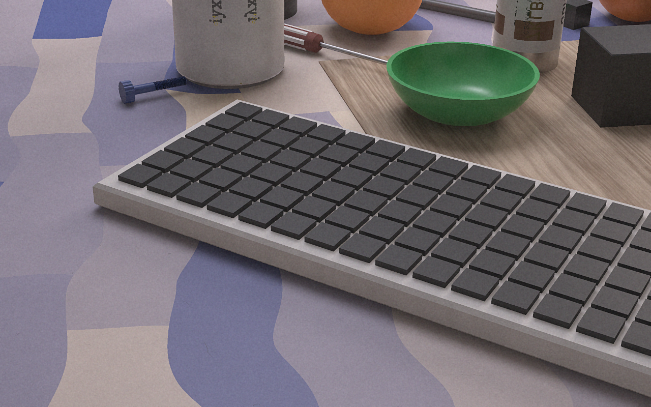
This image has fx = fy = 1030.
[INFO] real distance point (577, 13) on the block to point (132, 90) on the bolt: 348 millimeters
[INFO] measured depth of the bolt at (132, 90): 651 millimeters
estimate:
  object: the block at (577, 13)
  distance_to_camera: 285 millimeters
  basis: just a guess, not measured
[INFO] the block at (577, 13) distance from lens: 784 millimeters
